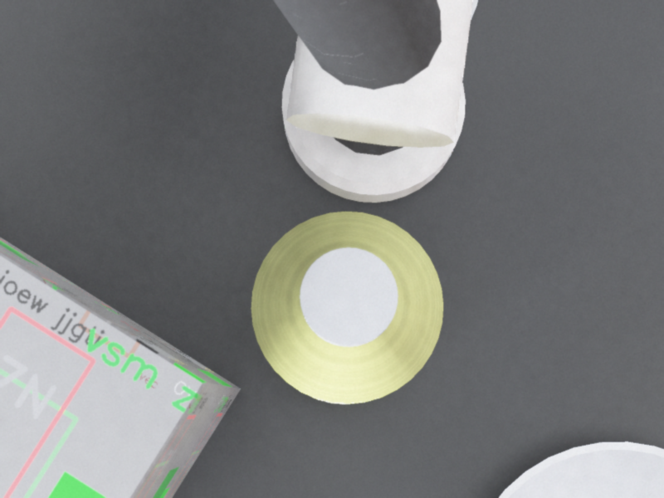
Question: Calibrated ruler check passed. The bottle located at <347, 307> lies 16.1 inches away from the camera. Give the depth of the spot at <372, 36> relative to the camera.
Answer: Measured from the camera, the spot at <372, 36> is 14.7 inches away.

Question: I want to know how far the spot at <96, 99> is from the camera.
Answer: Seen from the camera, the spot at <96, 99> lies at a depth of 22 inches.

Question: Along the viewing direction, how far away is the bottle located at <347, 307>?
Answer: The camera depth at the bottle located at <347, 307> is 16.1 inches.

